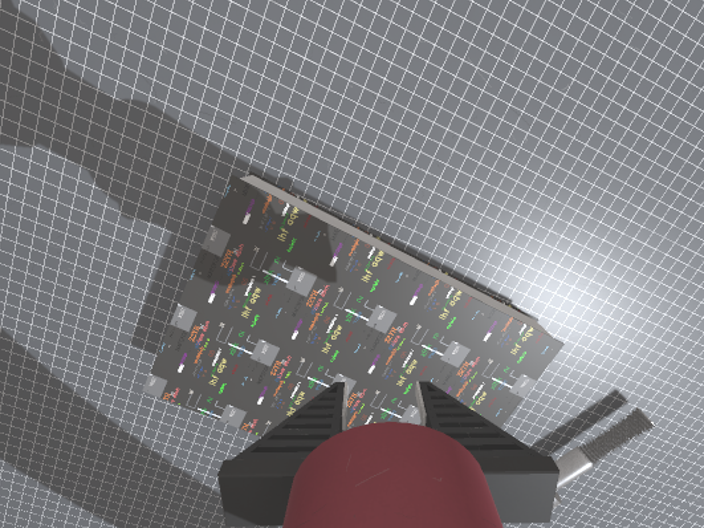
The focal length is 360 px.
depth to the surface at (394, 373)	22 cm
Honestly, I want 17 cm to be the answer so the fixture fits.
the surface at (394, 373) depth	22 cm
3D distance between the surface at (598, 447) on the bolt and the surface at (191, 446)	30.4 cm
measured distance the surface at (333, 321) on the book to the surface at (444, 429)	10.3 cm
